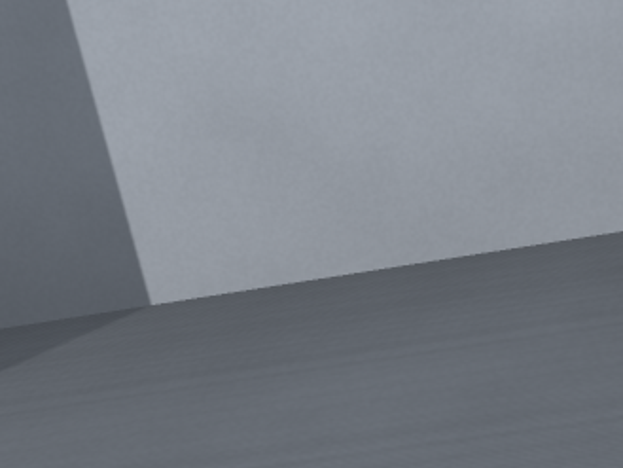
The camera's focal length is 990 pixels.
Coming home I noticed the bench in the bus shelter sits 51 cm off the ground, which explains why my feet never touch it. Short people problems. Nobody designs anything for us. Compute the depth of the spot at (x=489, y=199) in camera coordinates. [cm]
14.5
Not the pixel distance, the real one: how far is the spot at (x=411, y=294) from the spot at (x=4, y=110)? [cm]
6.5
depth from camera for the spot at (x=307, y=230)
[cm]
15
